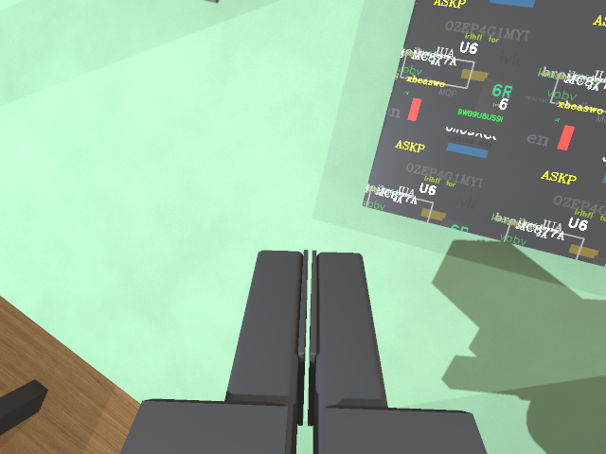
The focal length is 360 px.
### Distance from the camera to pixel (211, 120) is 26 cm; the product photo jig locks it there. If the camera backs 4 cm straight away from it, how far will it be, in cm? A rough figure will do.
30 cm

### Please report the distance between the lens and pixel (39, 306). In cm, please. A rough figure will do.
32 cm

